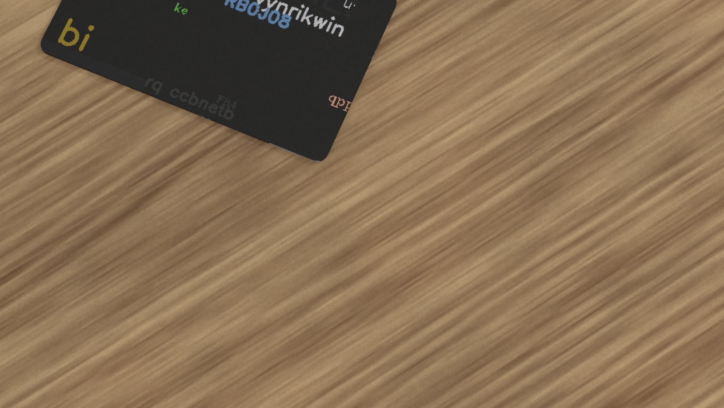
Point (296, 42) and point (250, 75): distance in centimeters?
1.6 centimeters.
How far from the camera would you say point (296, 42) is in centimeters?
59.8 centimeters.
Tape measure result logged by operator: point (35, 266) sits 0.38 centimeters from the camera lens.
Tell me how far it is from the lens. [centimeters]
It looks closer to 57.7 centimeters, so I'd double-check that 0.38 centimeters.
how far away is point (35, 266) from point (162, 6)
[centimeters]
8.1 centimeters.
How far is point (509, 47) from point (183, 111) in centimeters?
9.1 centimeters.
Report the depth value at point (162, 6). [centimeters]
60.1 centimeters.
